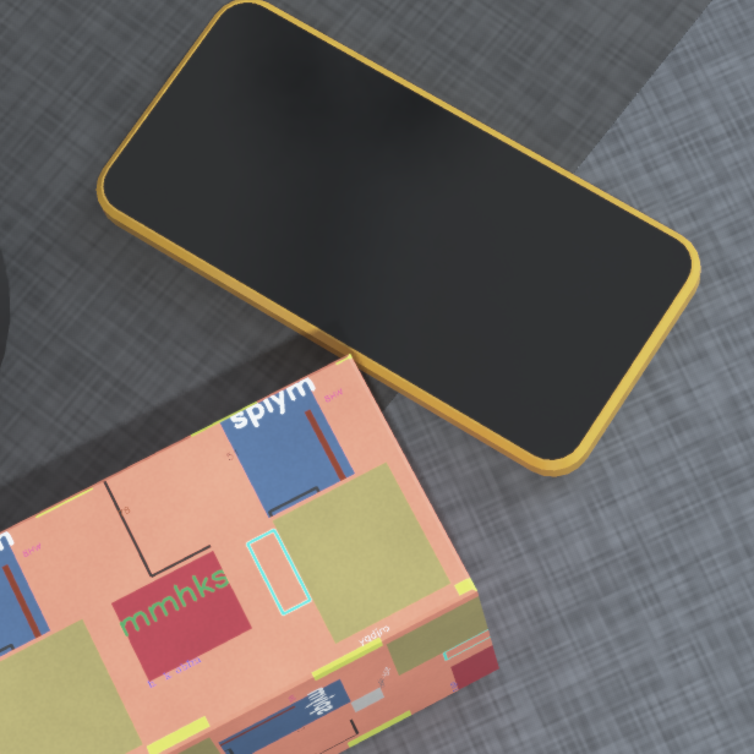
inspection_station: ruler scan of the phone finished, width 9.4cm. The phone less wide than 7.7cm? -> No.
